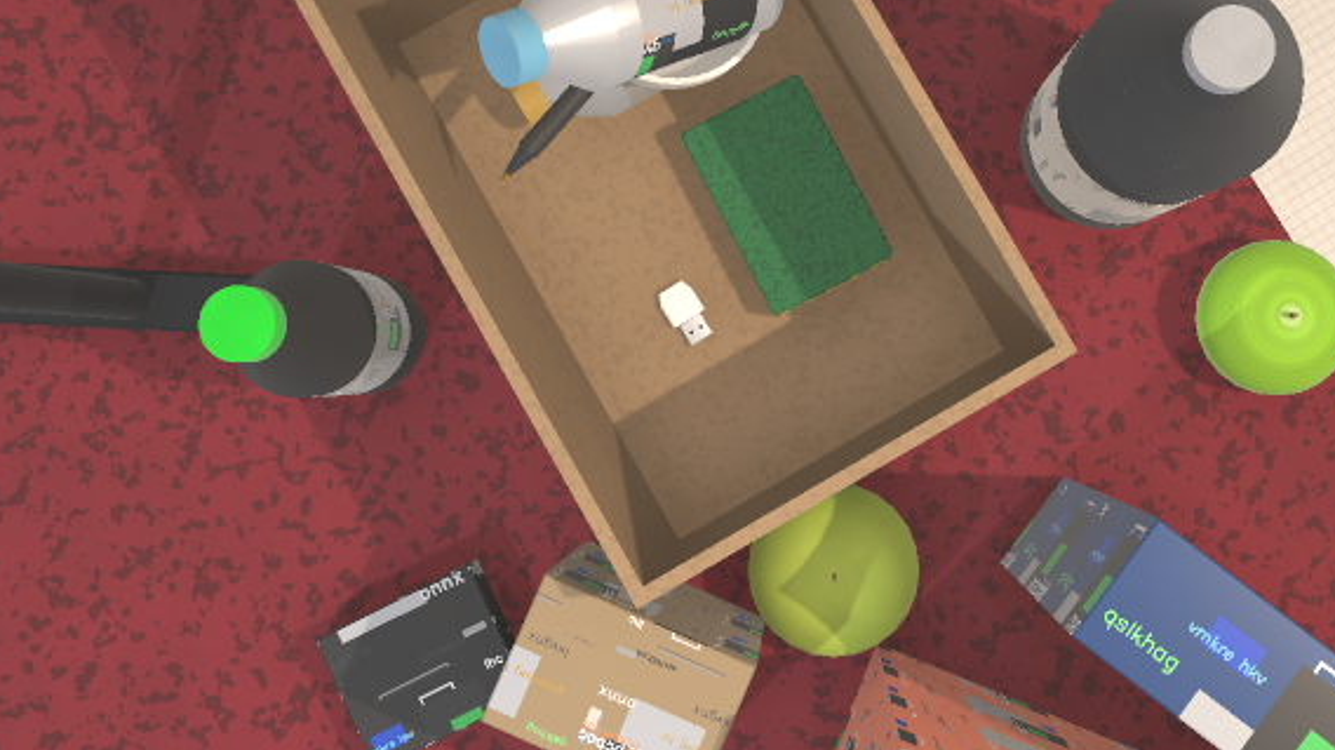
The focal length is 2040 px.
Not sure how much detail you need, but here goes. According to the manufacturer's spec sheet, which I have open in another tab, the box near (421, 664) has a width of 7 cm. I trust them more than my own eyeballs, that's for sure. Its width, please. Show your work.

True span = 7.0 cm, as given
Answer: 7.0 cm
